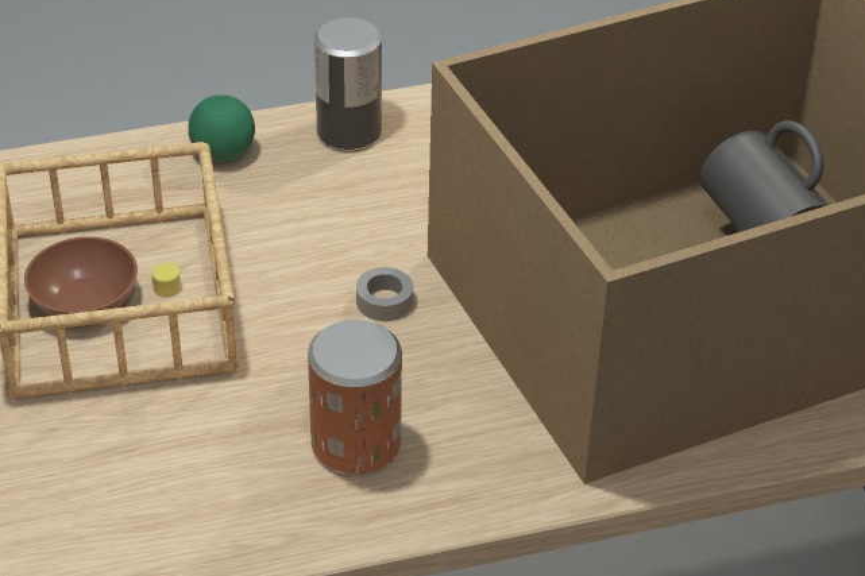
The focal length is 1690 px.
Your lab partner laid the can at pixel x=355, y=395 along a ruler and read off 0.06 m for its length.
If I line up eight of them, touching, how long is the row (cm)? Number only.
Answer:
48
